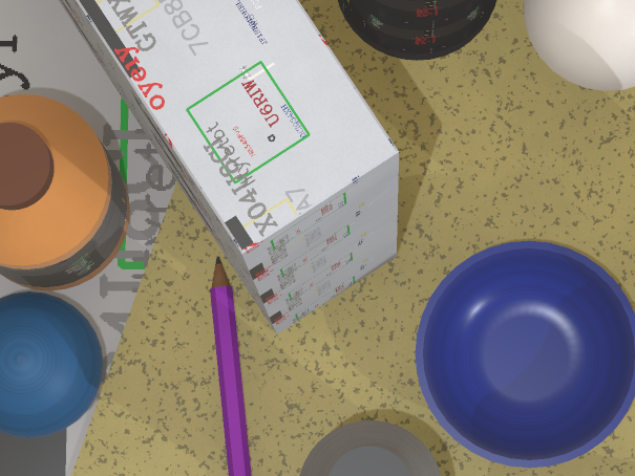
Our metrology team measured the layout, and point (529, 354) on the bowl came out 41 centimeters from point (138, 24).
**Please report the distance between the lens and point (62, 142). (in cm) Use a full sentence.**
The range from the camera to point (62, 142) is 138.7 cm.

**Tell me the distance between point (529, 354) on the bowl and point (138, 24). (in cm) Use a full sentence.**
From point (529, 354) on the bowl to point (138, 24) it is 41 cm.

